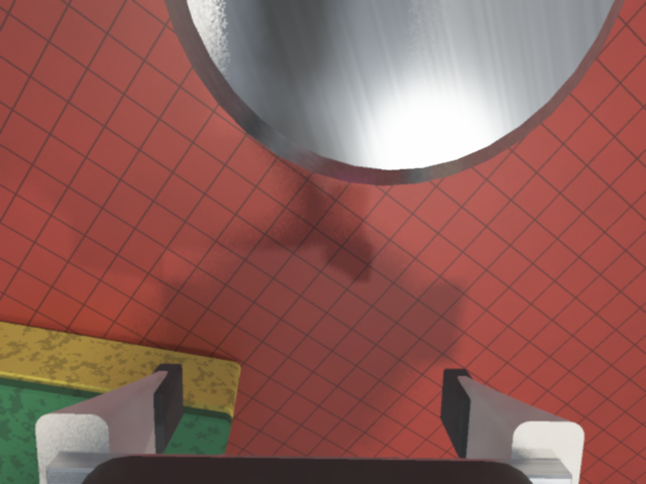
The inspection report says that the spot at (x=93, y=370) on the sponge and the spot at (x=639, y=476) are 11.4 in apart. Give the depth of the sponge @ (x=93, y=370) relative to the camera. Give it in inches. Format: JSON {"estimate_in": 7.7}
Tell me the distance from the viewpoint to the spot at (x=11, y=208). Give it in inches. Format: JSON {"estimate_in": 7.6}
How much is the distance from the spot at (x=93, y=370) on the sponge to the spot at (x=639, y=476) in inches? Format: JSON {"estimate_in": 11.4}
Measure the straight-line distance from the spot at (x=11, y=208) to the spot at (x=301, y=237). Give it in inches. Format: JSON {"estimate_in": 4.6}
